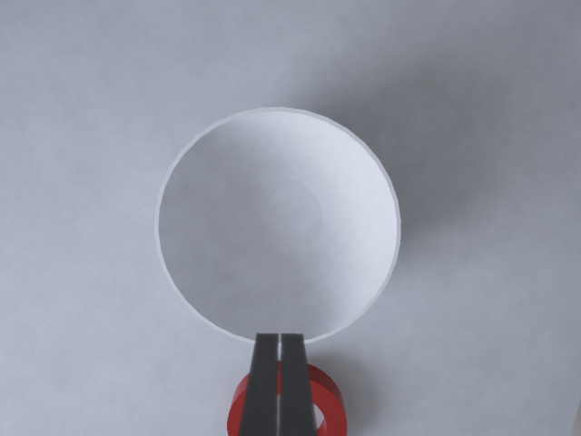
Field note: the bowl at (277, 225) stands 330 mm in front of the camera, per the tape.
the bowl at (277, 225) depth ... 330 mm
